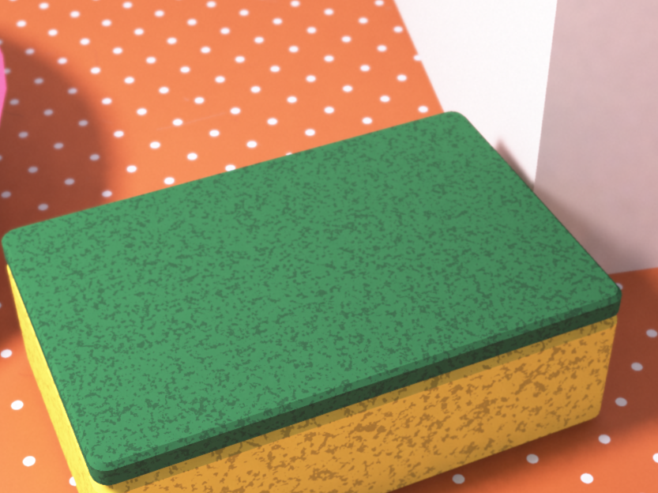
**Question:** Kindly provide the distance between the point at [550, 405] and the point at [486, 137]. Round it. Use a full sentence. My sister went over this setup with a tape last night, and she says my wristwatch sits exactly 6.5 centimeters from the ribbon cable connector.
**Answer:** From the point at [550, 405] to the point at [486, 137] it is 9 centimeters.

